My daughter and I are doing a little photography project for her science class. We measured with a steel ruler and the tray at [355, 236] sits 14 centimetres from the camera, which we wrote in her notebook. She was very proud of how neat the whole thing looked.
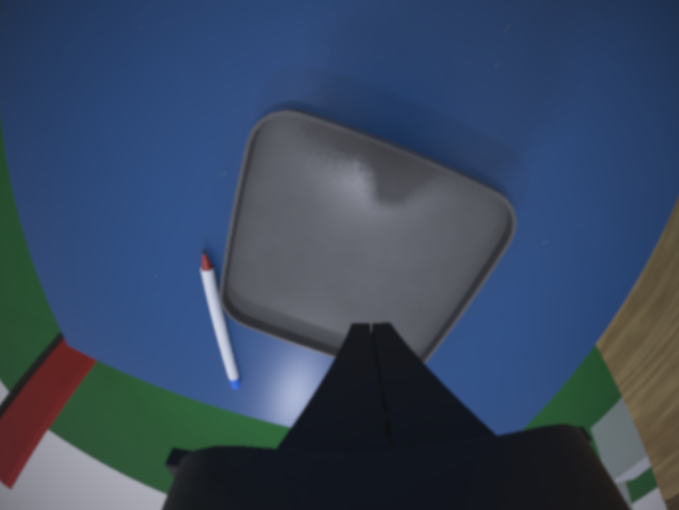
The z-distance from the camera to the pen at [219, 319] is 17.2 centimetres.
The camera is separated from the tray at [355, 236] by 14 centimetres.
